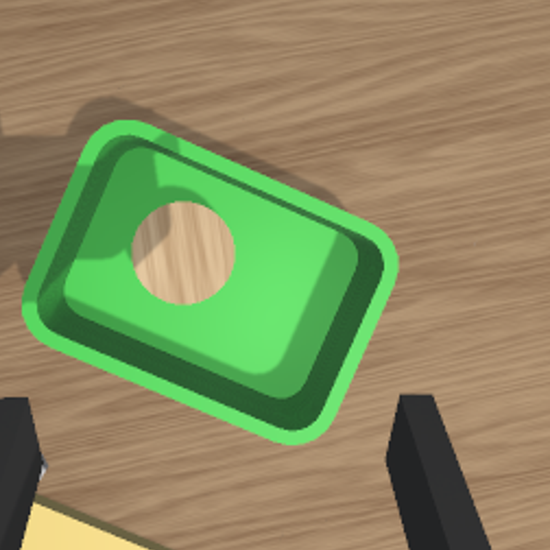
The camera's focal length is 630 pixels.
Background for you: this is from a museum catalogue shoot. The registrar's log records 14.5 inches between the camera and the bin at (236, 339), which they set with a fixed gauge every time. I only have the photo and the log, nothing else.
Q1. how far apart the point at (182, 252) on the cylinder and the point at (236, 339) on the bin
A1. In the real scene, the point at (182, 252) on the cylinder and the point at (236, 339) on the bin are separated by 2.6 inches, point to point.

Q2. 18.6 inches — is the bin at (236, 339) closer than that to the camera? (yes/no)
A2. Yes.

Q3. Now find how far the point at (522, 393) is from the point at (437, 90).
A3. Measured in 3D, the distance from the point at (437, 90) to the point at (522, 393) is 7.3 inches.

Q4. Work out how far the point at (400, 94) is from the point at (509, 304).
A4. The vector from the point at (400, 94) to the point at (509, 304) has a length of 5.5 inches.

